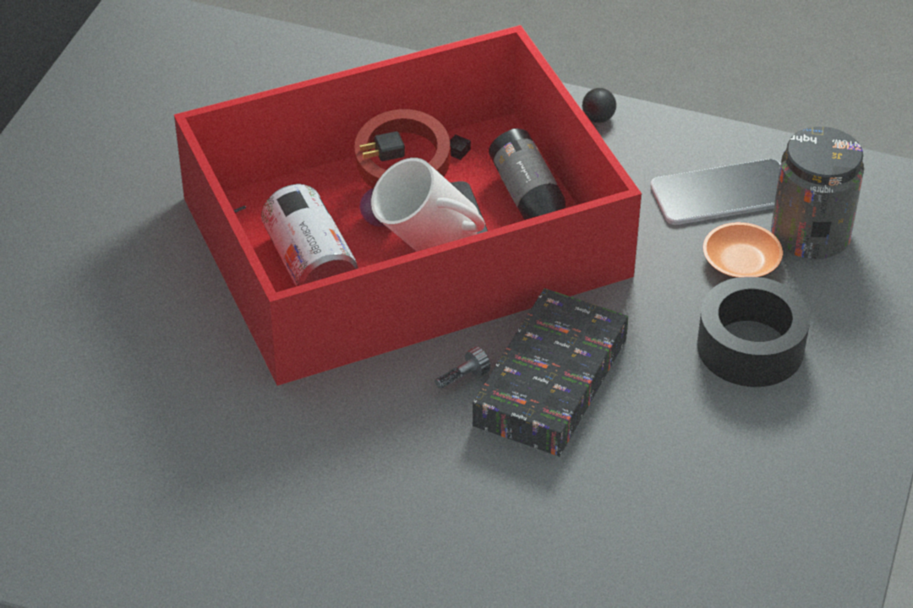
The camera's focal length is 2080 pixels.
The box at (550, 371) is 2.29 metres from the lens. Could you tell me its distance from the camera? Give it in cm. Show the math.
Depth = 229.0 cm (your figure)
There's nothing to calculate: the depth is 229.0 cm.
